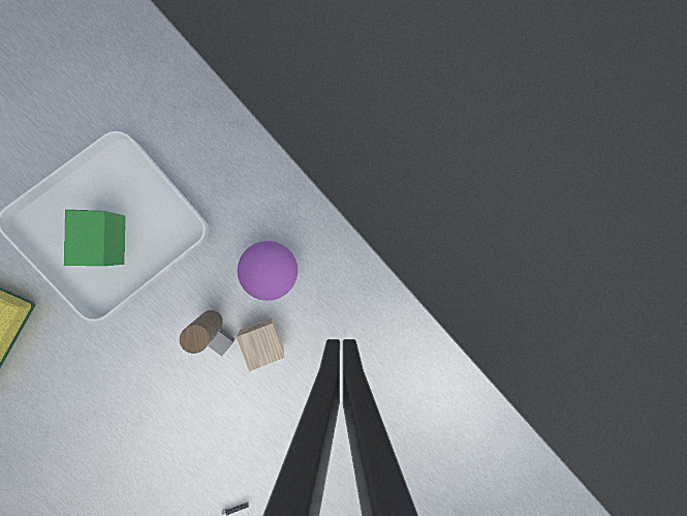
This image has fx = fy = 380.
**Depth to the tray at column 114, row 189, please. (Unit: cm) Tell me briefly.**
Close to 41.3 centimetres.

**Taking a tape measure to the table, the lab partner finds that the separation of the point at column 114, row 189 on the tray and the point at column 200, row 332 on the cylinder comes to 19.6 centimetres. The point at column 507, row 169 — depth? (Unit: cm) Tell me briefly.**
That's 149.4 centimetres.

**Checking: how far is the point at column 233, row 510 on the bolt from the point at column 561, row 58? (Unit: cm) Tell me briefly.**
I get 182.3 centimetres.

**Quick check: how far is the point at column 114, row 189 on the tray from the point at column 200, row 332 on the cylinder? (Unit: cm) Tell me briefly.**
19.6 centimetres, as you mentioned.

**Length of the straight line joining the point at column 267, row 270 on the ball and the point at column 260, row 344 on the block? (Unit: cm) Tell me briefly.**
Straight line: 8.4 centimetres.

